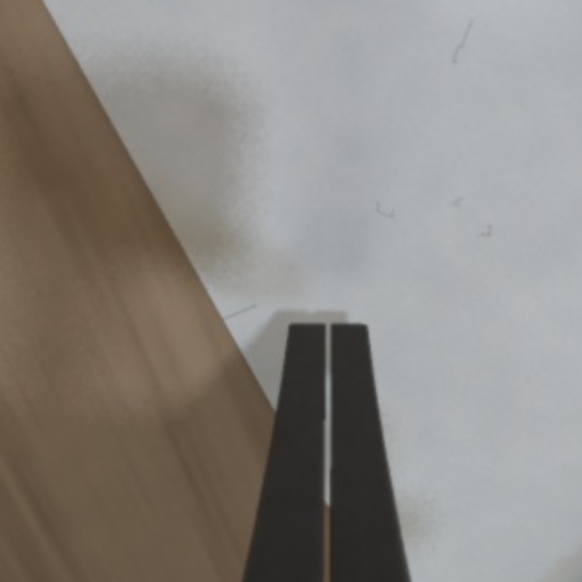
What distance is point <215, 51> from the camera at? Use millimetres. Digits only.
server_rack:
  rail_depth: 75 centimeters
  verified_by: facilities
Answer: 116
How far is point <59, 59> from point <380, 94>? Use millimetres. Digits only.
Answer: 57
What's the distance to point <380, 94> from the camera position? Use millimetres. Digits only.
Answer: 116
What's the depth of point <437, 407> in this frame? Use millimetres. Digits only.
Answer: 139
